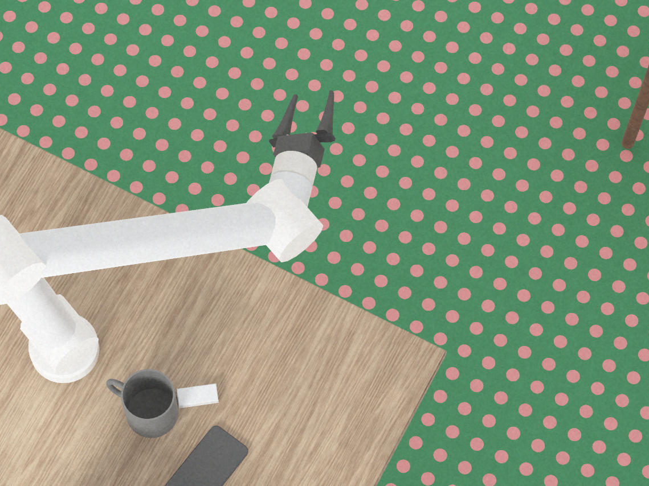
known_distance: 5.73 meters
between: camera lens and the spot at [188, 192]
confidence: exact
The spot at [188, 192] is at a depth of 5.73 meters.
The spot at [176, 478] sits 4.32 meters from the camera.
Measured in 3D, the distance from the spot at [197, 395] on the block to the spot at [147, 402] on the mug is 0.1 meters.
